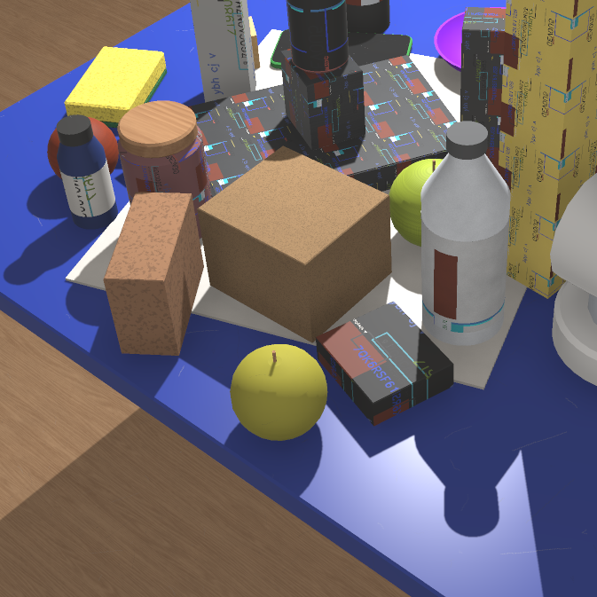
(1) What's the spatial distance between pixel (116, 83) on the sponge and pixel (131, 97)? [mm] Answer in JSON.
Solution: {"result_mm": 32}
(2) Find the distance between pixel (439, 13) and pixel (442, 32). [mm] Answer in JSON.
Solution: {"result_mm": 88}
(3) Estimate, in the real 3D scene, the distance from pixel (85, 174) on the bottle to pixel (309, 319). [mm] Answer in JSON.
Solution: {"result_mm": 256}
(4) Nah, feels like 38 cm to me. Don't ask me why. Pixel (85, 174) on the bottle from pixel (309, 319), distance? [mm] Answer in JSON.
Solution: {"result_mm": 256}
